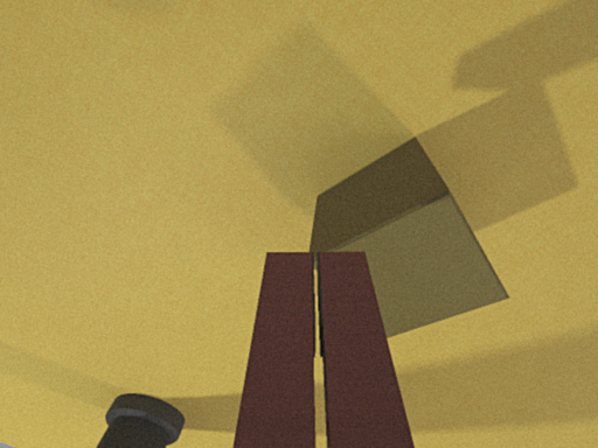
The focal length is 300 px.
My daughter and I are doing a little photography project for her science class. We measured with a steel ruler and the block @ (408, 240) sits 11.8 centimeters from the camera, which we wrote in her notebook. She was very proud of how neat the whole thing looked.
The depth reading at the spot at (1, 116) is 17.8 centimeters.
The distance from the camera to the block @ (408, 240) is 11.8 centimeters.
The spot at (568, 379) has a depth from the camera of 24.7 centimeters.
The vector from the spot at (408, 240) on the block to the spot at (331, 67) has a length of 8.9 centimeters.
